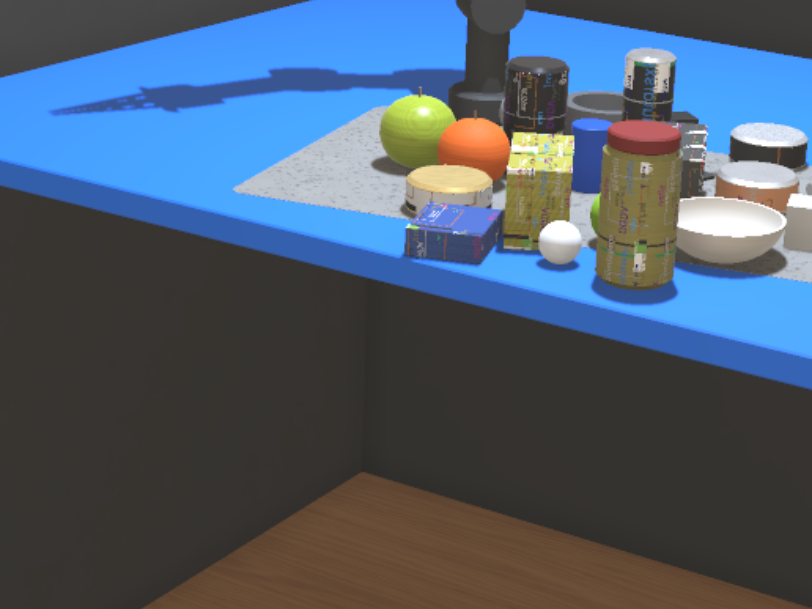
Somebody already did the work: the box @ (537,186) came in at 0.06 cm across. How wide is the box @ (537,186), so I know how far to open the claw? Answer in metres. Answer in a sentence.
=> About 0.06 m, going by the photo. Is 0.06 cm a typo?
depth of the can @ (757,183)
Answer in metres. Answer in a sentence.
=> It's 1.95 m away.
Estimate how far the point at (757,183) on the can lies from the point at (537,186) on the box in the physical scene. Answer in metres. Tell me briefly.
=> roughly 0.27 m
